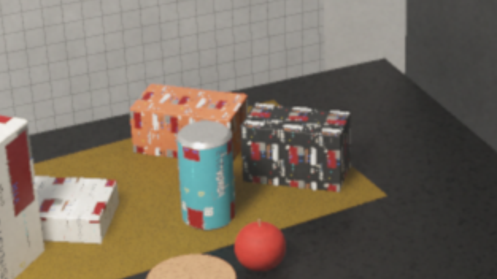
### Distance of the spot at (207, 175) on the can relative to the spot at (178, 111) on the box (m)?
Just about 0.2 m.

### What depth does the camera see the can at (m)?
Around 1.64 m.

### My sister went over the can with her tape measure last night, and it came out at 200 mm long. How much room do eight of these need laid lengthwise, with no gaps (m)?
That would be 1.6 m.

